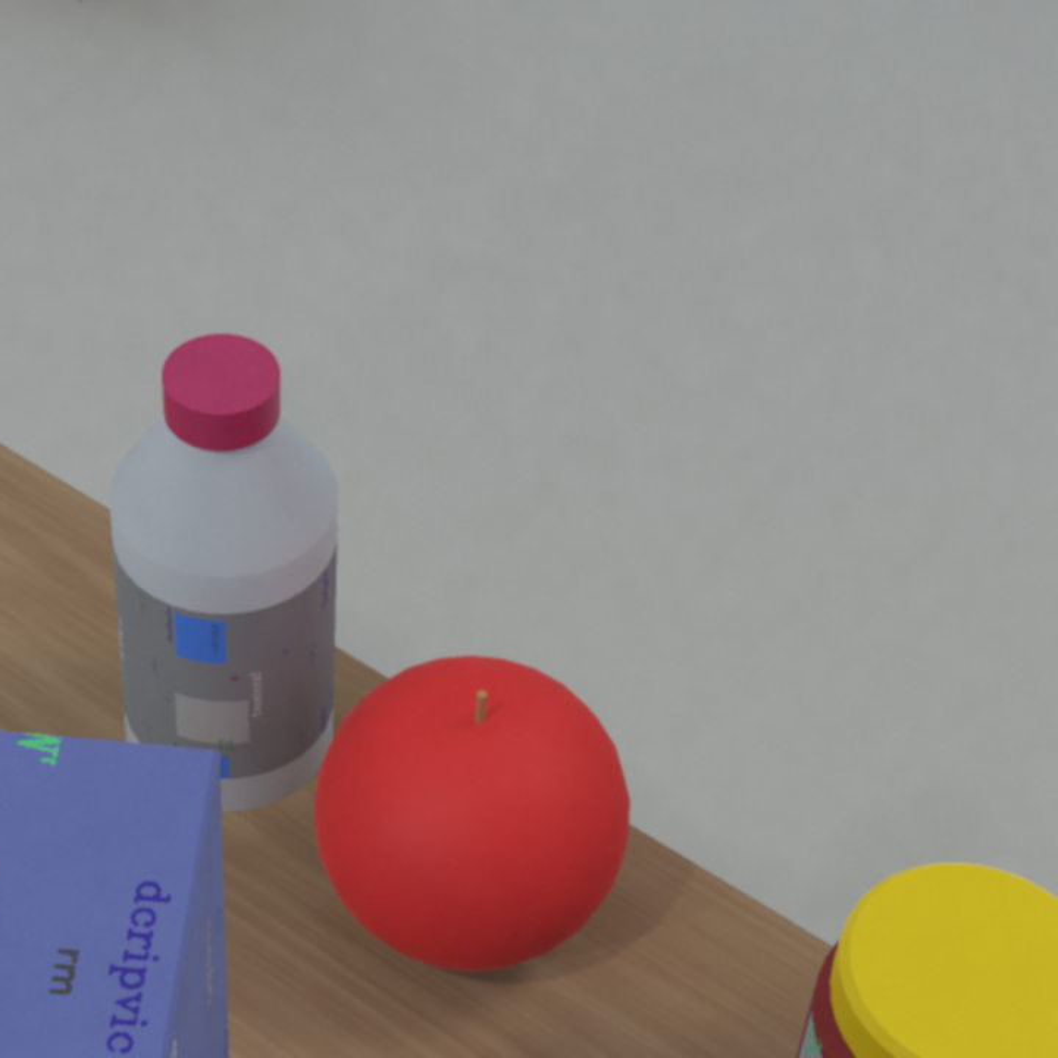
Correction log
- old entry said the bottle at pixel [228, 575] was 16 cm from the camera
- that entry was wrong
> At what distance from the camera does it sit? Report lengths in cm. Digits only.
65.1
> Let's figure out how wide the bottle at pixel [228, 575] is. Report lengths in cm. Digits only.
5.8
